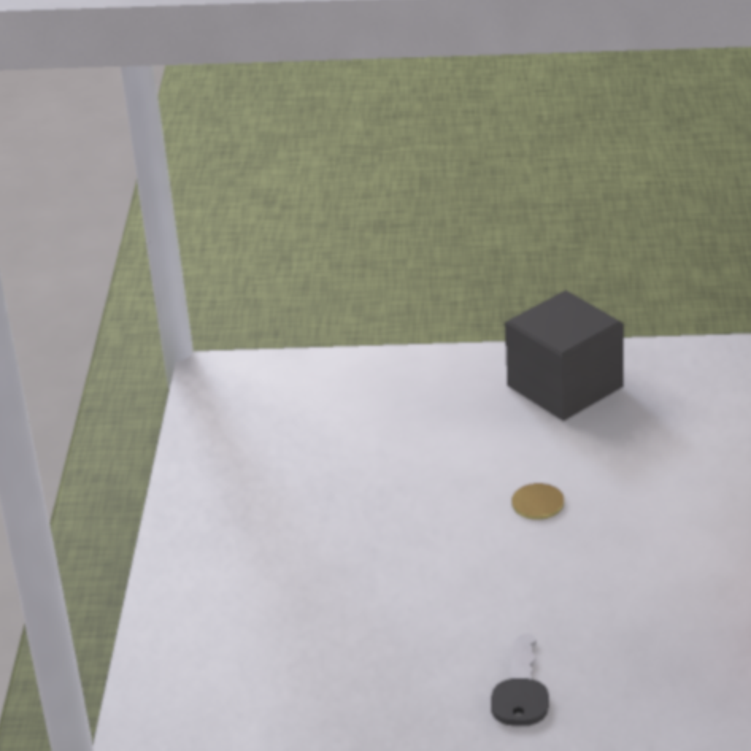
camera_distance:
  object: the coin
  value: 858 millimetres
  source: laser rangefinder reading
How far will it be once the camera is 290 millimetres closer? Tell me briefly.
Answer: That comes to 568 millimetres.
